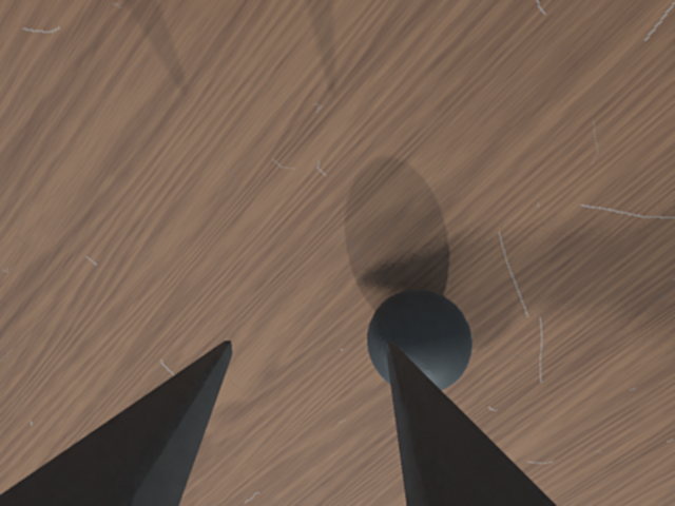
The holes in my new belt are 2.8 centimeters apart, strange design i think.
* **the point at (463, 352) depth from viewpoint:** 14 centimeters.
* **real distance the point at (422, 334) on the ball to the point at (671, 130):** 12 centimeters.
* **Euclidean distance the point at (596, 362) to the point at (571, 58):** 13 centimeters.
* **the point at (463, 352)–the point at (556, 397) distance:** 8 centimeters.
